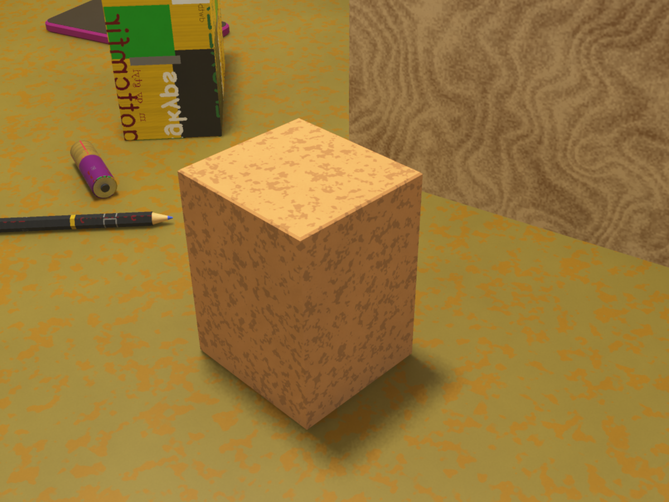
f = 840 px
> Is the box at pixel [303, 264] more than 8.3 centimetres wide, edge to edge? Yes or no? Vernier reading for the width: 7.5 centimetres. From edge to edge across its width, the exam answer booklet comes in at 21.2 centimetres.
No
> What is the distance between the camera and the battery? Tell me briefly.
38.3 centimetres.
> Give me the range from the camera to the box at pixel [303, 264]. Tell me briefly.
That's 23 centimetres.
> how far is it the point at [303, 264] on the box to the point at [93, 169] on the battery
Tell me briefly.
18.8 centimetres
